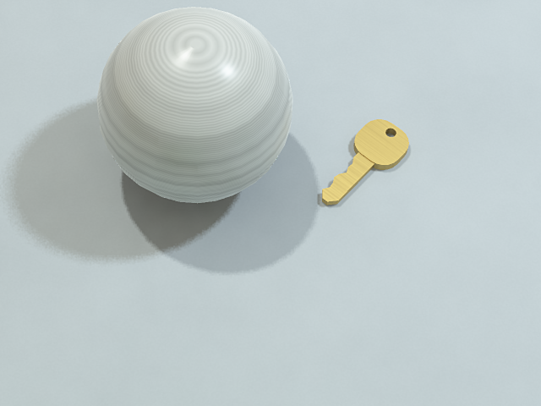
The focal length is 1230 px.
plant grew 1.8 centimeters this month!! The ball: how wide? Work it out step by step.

Distance from the camera ≈ 41.0 cm
Edges: (98, 115), (291, 94)
Size in the image = √((291 - 98)² + (115 - 94)²) = 194 px
Real size = distance from the camera · size in the image / focal length = 41.0 · 194 / 1230 = 6.5 cm
